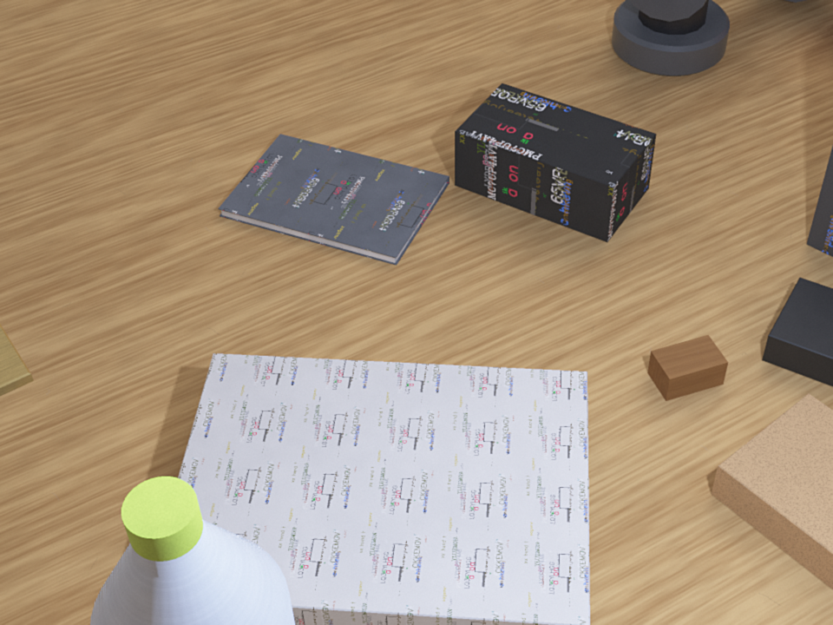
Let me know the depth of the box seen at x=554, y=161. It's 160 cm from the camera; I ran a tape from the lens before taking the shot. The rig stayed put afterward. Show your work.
Depth = 160.0 cm (your figure)
There's nothing to calculate: the depth is 160.0 cm.
